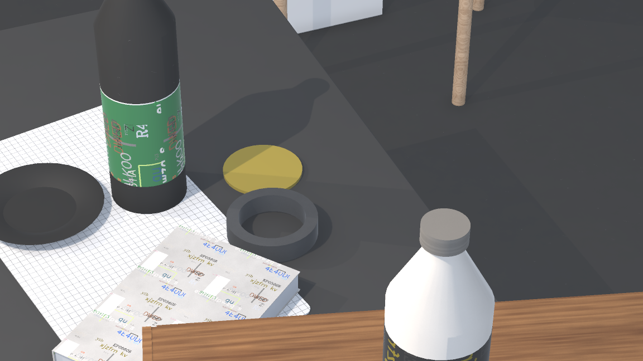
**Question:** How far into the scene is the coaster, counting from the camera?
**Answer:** 180 cm

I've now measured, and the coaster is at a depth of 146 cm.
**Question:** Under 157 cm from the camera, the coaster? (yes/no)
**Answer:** Yes

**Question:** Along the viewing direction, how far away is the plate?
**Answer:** 142 cm

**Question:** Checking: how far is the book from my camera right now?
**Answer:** 129 cm

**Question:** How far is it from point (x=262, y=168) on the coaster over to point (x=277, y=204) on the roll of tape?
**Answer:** 7 cm

